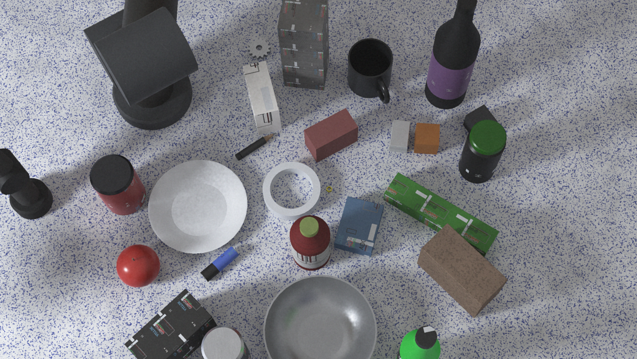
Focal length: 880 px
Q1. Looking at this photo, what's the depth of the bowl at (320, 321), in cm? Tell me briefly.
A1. Depth: 147 cm.

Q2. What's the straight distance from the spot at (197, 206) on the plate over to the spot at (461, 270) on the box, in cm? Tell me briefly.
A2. I get 48 cm.

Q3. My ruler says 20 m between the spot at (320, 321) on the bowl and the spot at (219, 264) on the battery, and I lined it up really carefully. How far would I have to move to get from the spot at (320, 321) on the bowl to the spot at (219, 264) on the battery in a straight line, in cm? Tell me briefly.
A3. Roughly 20 cm. The 20 m figure must have the wrong number or unit.

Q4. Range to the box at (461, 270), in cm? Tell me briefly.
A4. Depth: 141 cm.

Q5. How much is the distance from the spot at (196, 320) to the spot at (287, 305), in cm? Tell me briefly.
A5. My estimate is 16 cm.

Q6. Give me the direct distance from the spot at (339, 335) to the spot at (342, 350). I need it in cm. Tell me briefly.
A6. Estimated: 3 cm.

